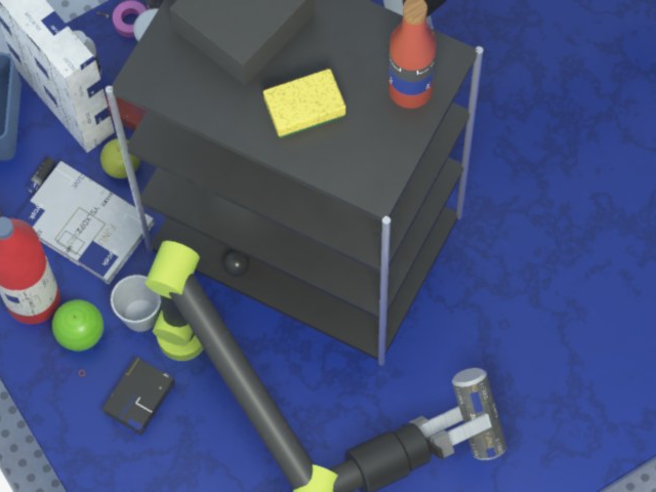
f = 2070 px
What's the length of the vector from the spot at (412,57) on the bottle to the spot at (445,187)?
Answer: 0.54 meters
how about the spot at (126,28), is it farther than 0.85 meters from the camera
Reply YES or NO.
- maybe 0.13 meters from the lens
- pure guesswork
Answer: YES
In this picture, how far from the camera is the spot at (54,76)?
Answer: 3.23 meters
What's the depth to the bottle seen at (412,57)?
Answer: 2.66 meters
